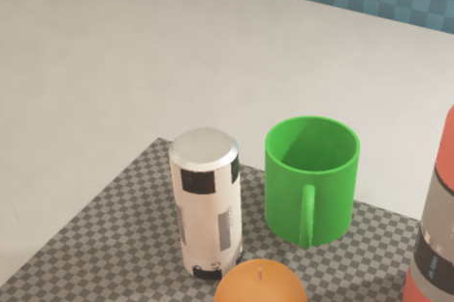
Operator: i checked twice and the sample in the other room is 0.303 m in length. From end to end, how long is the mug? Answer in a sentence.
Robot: I'd say 0.122 m.
